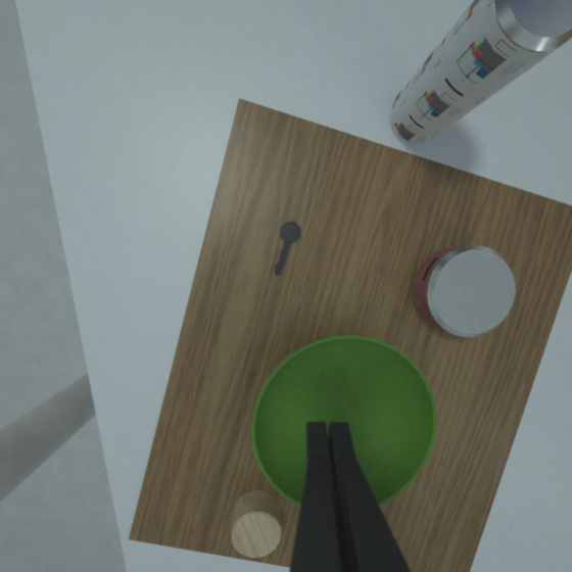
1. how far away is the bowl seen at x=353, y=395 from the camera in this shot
29.9 centimetres
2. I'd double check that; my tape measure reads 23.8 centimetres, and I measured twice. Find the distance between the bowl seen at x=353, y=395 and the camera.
23.8 centimetres
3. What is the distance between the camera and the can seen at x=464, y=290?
21.1 centimetres
